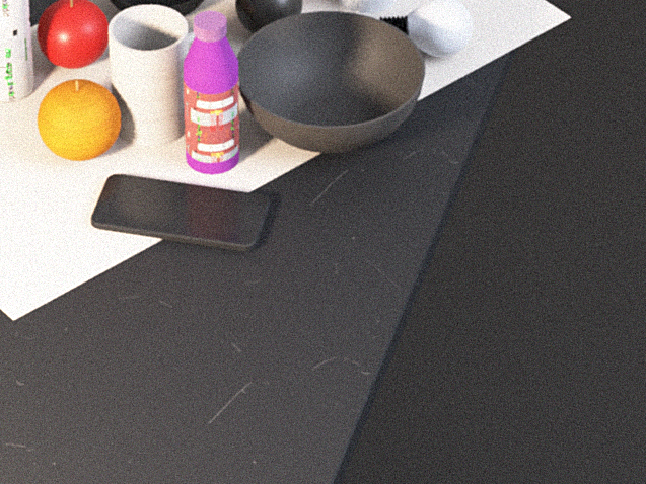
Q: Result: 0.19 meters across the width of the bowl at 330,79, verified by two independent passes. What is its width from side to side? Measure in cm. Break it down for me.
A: True size = 19.0 cm (from the question)
No estimate is needed, so the answer is 19.0 cm.
